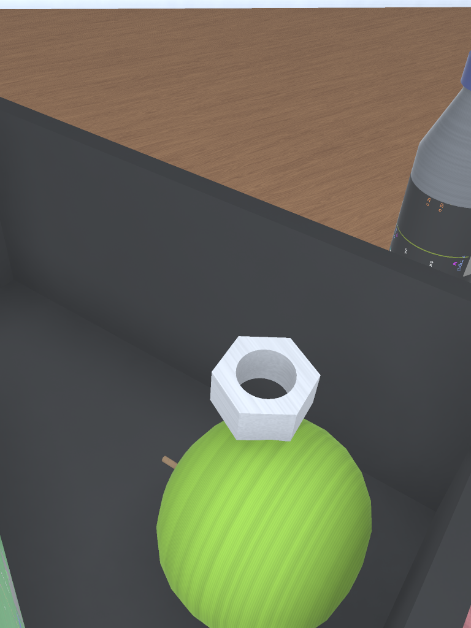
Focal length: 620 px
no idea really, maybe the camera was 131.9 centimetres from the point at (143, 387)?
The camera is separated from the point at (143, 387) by 33 centimetres.
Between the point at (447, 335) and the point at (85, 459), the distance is 17.5 centimetres.
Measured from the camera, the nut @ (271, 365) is 22.1 centimetres away.
